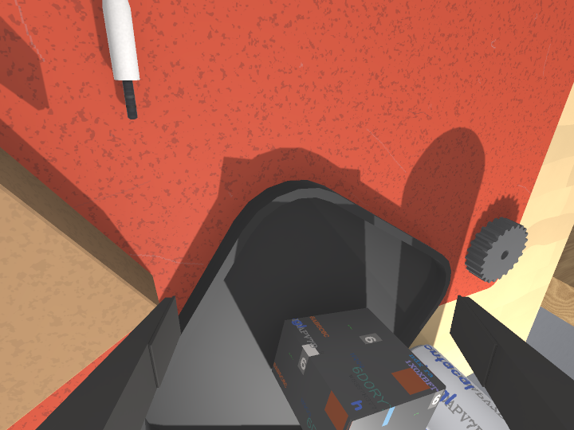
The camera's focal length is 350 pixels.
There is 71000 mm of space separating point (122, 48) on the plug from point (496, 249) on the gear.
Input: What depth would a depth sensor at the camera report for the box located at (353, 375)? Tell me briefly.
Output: Roughly 187 mm.
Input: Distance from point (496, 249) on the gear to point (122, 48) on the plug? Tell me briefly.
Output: I think there's been a mix-up: it looks like 280 mm, not 71000 mm.
